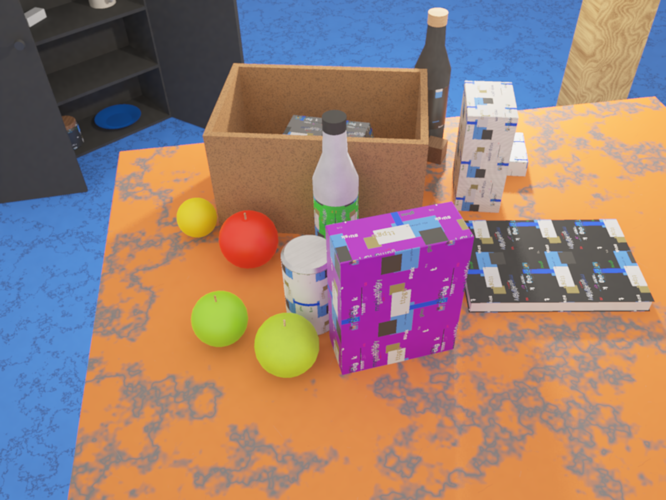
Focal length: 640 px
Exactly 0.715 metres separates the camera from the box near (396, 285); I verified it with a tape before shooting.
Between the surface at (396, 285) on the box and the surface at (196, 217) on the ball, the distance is 0.376 metres.
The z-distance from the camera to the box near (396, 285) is 0.715 metres.
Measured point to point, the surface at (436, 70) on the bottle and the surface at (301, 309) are 0.49 metres apart.
